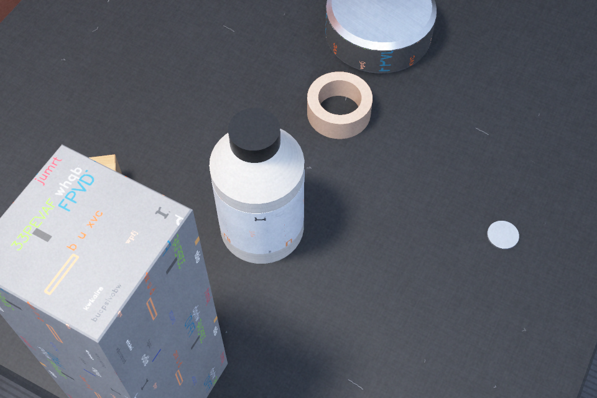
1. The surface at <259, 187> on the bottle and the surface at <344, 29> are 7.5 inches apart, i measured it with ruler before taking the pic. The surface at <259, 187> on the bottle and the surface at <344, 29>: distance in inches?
It's 7.5 inches, as stated.
